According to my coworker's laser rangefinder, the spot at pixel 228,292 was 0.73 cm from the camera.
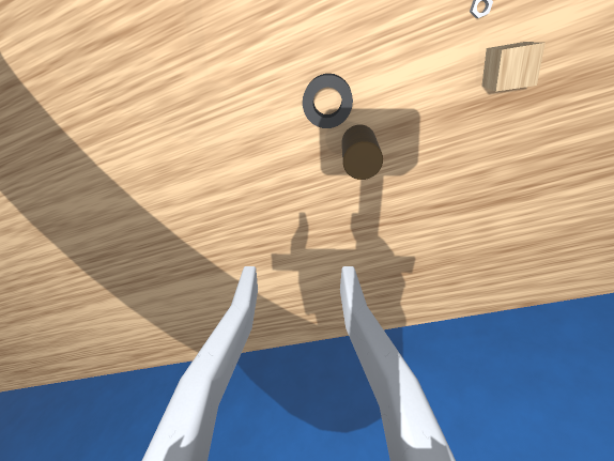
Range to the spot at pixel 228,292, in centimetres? It looks closer to 54.3 cm, so I'd double-check that 0.73 cm.
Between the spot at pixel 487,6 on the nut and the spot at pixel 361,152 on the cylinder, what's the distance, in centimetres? 18 cm
